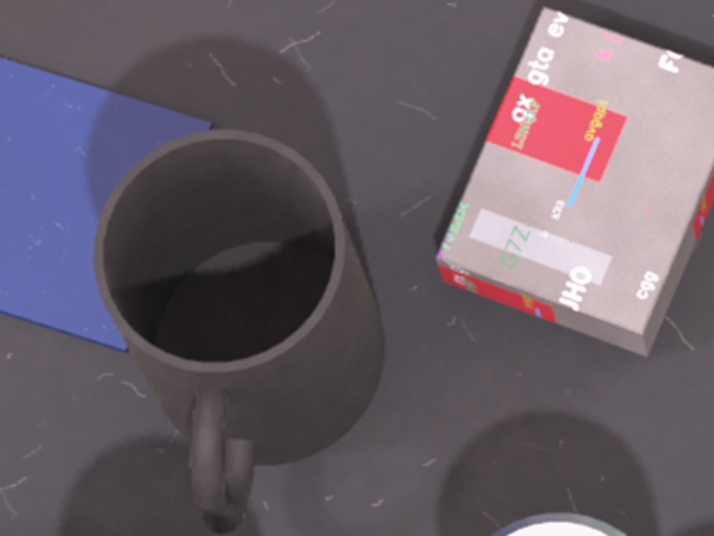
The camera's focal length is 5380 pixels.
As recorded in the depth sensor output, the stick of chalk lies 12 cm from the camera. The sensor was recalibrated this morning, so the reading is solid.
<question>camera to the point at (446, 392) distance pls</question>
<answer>About 176 cm</answer>
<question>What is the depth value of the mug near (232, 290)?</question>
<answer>About 178 cm</answer>
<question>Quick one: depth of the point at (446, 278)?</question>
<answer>About 177 cm</answer>
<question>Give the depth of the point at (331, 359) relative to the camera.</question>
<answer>About 170 cm</answer>
